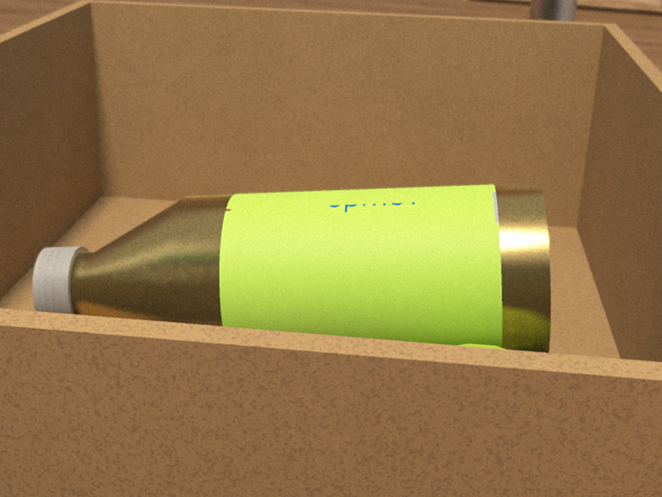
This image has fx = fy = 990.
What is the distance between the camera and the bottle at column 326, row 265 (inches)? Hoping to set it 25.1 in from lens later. 12.6 in
